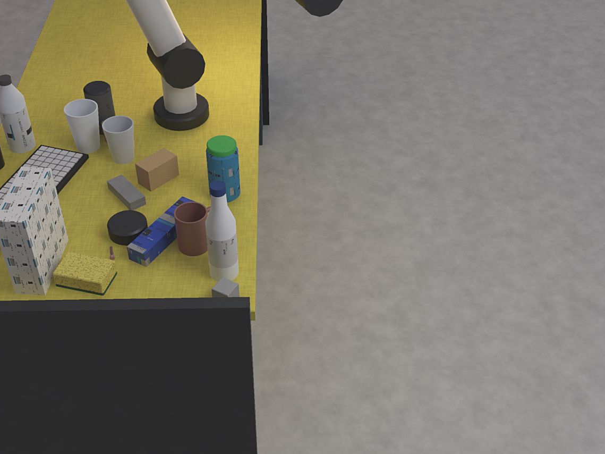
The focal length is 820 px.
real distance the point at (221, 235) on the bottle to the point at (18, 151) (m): 0.705
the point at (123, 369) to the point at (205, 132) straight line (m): 1.017
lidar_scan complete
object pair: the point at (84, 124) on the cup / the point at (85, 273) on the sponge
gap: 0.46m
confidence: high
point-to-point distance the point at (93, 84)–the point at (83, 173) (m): 0.237
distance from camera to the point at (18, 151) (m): 2.01
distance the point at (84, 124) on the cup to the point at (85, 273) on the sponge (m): 0.46
